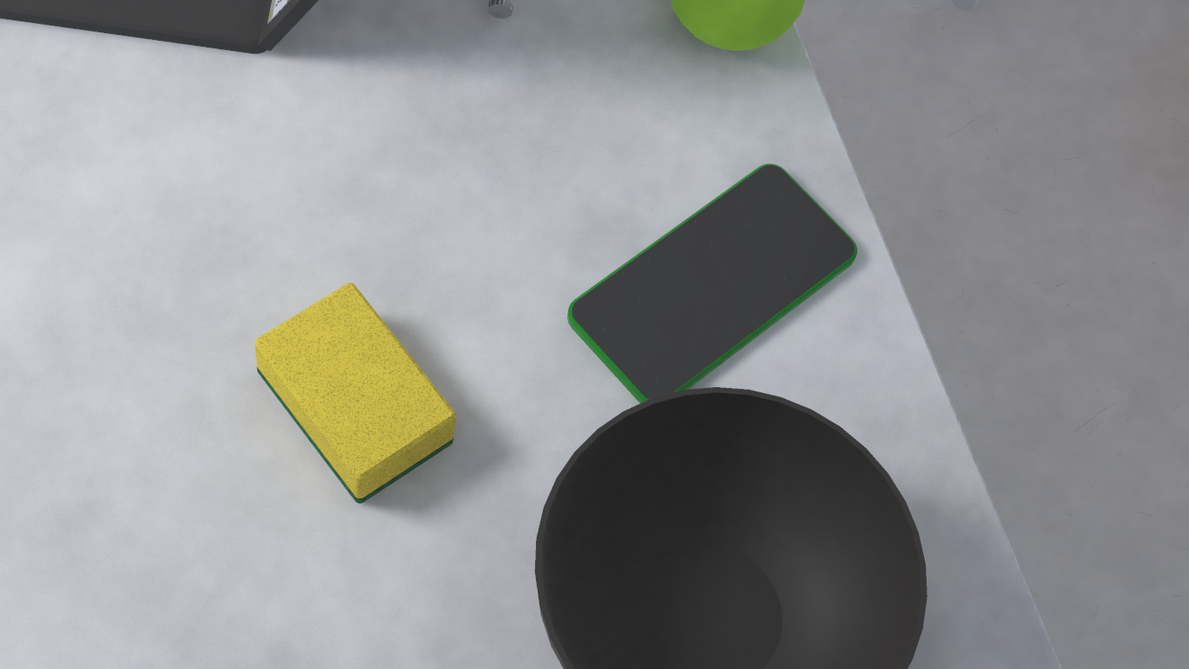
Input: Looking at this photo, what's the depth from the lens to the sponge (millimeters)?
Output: About 1038 millimetres.
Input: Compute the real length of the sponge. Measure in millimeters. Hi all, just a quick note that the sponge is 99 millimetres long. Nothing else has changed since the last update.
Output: 99 millimetres.
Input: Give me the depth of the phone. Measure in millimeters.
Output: About 1117 millimetres.
